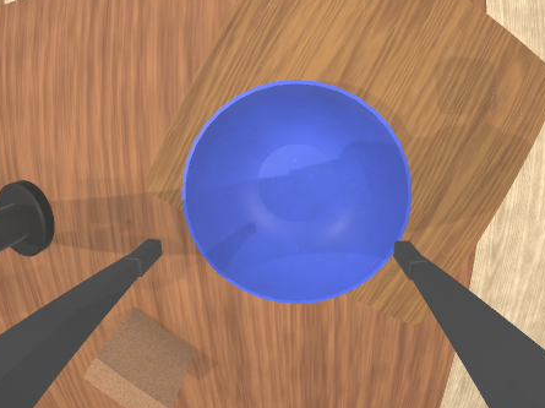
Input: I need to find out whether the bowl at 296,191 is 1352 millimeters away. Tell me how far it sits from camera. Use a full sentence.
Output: The distance from the camera to the bowl at 296,191 is 329 millimeters.
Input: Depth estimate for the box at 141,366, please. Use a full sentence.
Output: Seen from the camera, the box at 141,366 lies at a depth of 319 millimeters.
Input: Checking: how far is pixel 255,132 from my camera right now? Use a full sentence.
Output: The depth of pixel 255,132 is 306 millimeters.
